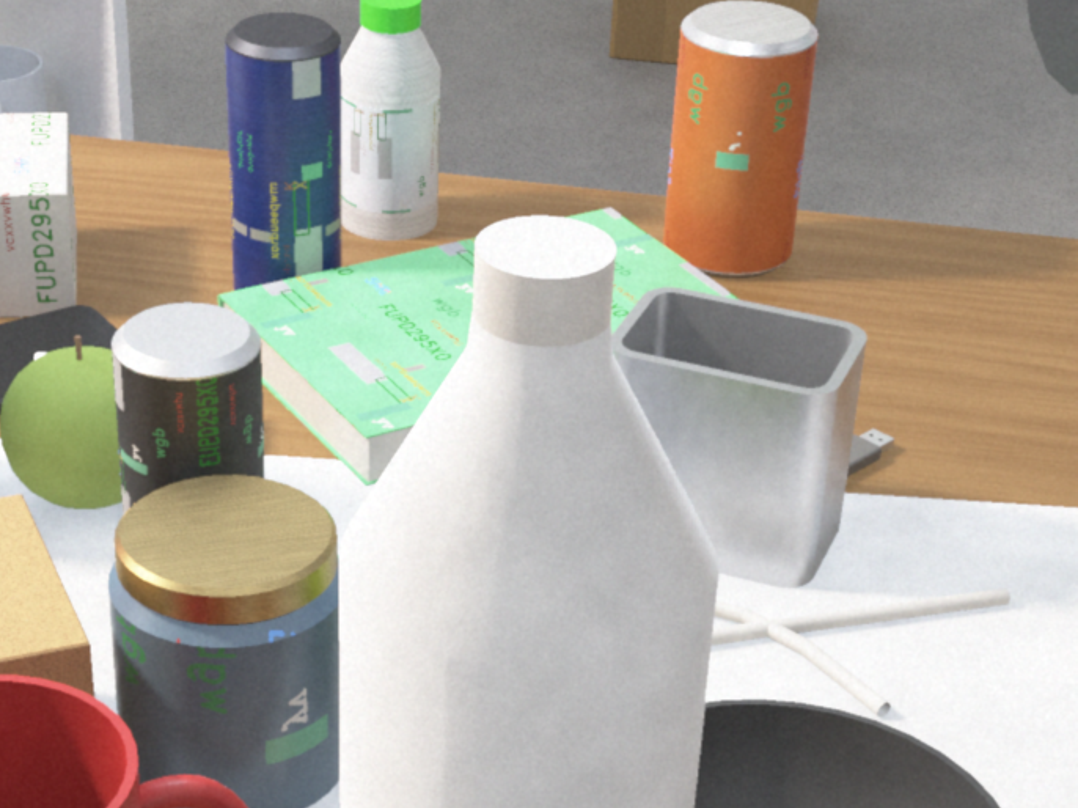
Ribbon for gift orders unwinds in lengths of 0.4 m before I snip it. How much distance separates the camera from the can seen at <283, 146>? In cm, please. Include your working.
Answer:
Physical span ~ 12.1 cm
Edge pixels: (281, 12), (290, 276)
Span in pixels = sqrt((290 - 281)**2 + (276 - 12)**2) = 264 px
Focal length ~ 2360 px
Depth = focal length * physical span / span in pixels = 2360 * 12.1 / 264 = 108.2 cm
